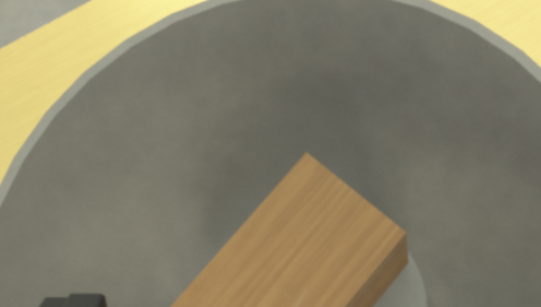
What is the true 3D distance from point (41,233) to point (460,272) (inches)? 4.9
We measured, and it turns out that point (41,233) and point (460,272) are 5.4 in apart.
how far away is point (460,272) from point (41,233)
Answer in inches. 5.4
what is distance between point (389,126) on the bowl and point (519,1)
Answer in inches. 3.2
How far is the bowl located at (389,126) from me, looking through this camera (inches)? 9.2
